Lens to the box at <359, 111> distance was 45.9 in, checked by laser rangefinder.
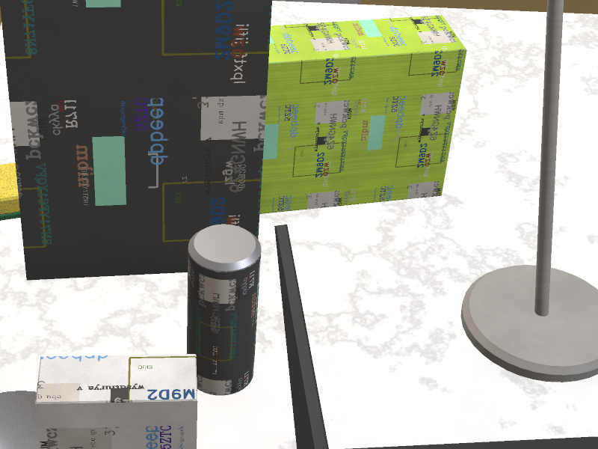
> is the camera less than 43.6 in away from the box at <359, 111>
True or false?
false
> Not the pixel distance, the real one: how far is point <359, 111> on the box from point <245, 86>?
I get 7.2 in.
